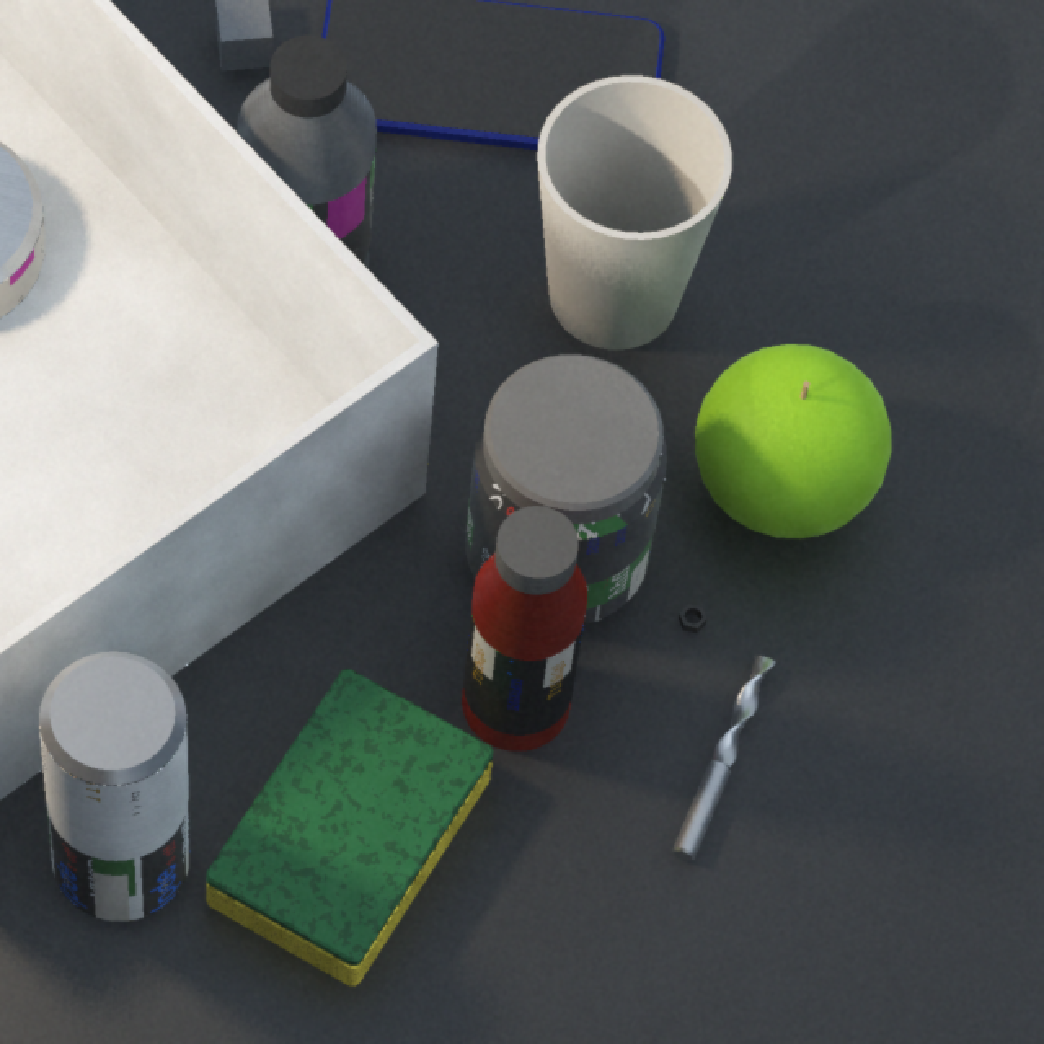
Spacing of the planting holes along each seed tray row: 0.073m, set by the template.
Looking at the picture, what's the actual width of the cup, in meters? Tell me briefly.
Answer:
0.07m
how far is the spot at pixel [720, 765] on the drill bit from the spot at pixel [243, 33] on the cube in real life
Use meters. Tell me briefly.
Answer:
approx 0.38m
